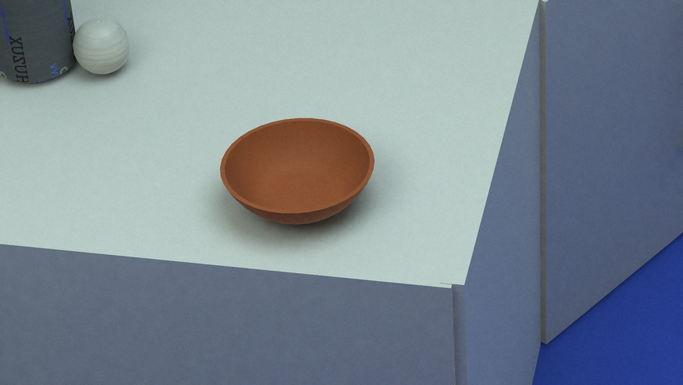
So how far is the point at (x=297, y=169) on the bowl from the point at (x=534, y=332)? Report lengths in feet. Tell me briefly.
1.2 ft

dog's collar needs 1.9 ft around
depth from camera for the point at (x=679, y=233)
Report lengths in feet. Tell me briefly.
Approximately 6.3 ft.

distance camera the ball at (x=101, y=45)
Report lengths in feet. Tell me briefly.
Depth: 5.1 ft.

